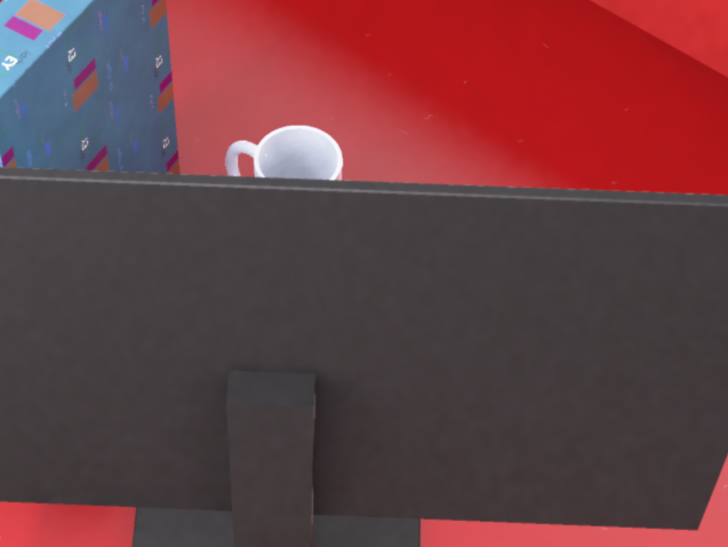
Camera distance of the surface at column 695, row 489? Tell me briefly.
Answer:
Approximately 125.1 centimeters.
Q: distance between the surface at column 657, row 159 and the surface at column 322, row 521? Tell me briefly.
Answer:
Just about 47.5 centimeters.
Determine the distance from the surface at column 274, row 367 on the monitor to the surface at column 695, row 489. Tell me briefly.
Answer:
Around 32 centimeters.
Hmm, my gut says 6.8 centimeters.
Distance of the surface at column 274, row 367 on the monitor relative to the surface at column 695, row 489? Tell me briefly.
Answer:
Somewhere around 32 centimeters.
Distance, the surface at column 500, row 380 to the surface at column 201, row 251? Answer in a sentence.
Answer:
I'd say 22.3 centimeters.
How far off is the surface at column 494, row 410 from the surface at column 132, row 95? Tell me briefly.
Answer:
About 43.7 centimeters apart.
